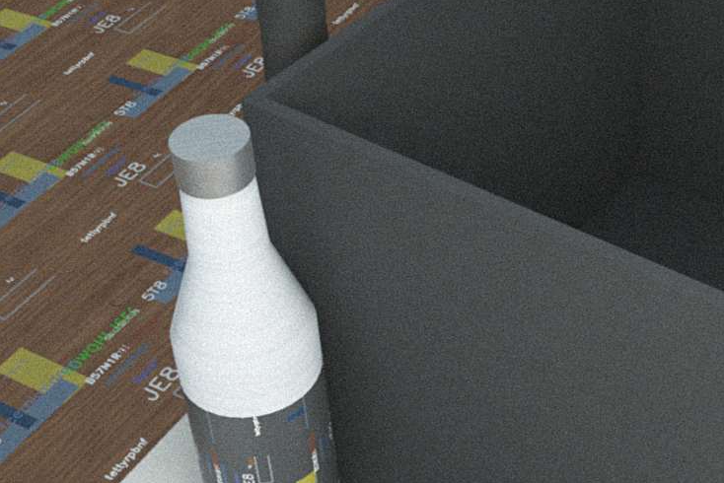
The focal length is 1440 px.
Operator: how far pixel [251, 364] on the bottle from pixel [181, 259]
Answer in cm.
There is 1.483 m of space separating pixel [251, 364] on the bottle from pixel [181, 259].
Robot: 148.3 cm.
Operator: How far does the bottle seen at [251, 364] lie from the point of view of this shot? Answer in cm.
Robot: 55.7 cm.
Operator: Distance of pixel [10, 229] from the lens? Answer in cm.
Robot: 211.2 cm.
